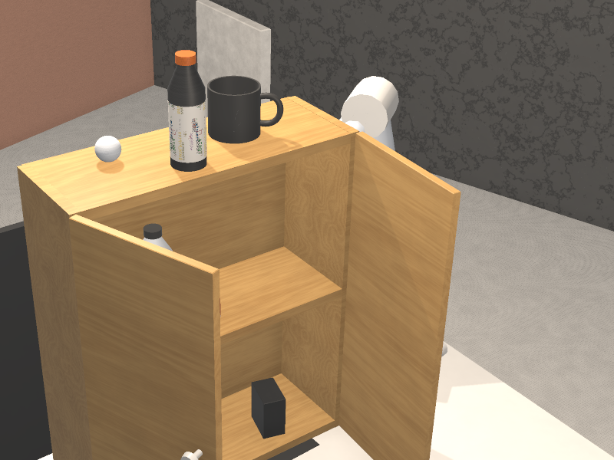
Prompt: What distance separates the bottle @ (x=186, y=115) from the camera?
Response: 1.48 m

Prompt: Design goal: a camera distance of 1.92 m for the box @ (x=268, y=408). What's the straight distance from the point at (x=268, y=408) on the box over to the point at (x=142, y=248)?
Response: 0.64 m

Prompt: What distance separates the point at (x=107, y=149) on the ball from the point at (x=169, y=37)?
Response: 4.09 m

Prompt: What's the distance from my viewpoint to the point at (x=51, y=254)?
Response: 1.5 m

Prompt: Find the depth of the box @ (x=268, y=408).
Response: 1.87 m

